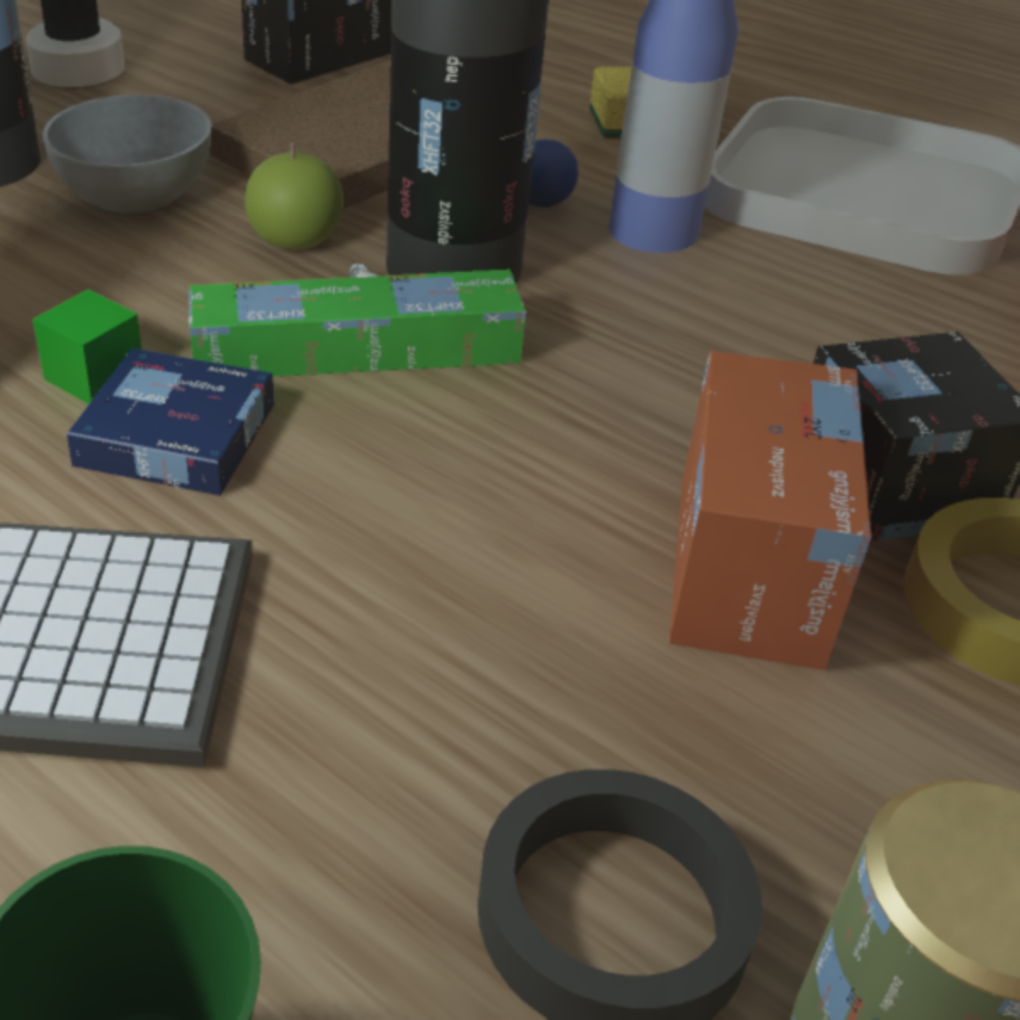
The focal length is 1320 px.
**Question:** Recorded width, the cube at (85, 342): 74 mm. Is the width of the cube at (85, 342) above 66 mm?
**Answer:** yes

